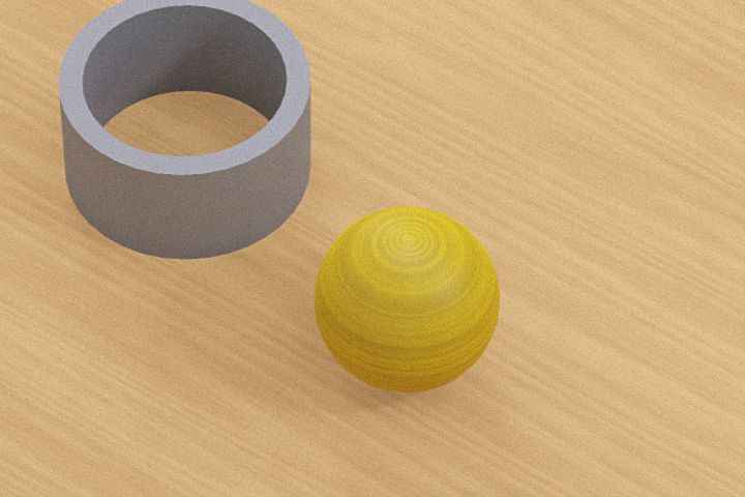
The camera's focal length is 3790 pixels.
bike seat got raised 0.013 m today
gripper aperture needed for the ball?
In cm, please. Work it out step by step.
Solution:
Depth ≈ 134.5 cm
Opposite edges: (314, 299), (499, 299)
Size in the image = 499 - 314 = 185 px
True size = depth * size in the image / focal length = 134.5 * 185 / 3790 = 6.6 cm
